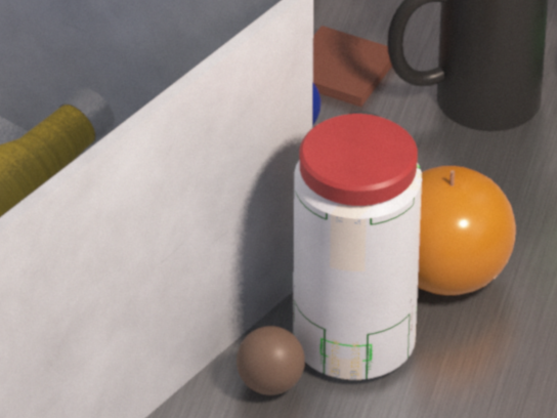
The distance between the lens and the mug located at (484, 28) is 2.11 meters.
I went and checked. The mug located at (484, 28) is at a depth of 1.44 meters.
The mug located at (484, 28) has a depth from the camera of 1.44 meters.
